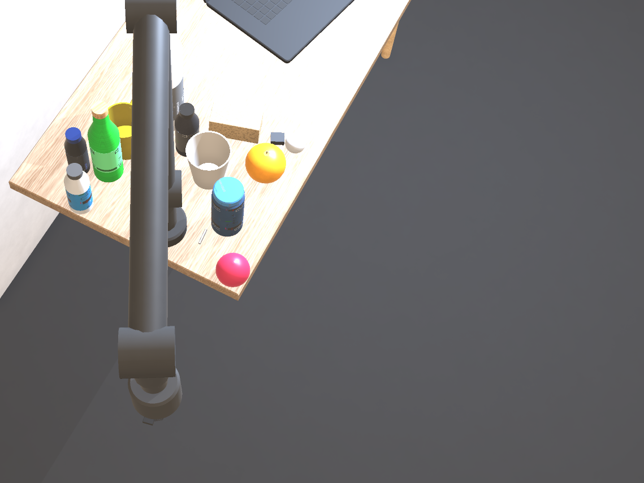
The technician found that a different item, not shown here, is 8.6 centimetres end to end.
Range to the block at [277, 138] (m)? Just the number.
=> 2.28
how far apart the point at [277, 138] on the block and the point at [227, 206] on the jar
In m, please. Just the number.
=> 0.27
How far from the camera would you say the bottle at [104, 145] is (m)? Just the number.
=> 2.09
